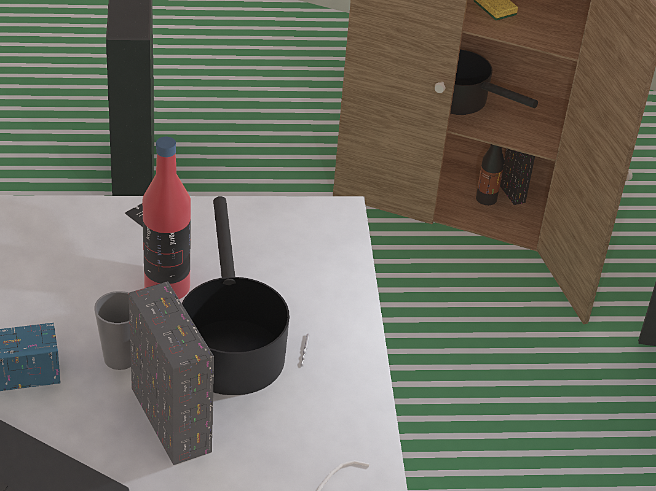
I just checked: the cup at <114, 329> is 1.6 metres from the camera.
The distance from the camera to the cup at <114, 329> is 1.6 metres.
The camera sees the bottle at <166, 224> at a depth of 1.7 metres.
